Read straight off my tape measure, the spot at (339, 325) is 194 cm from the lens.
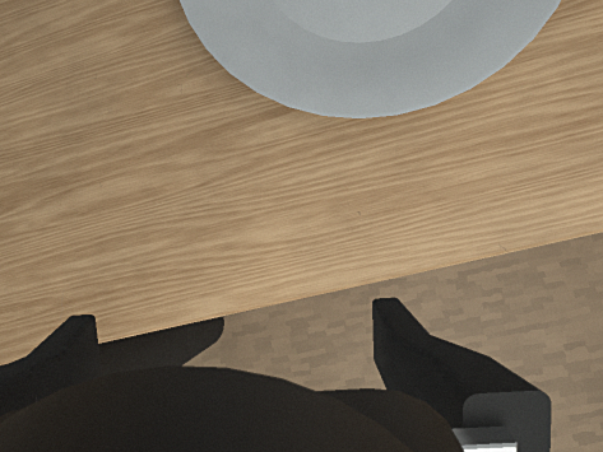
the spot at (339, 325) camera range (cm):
194
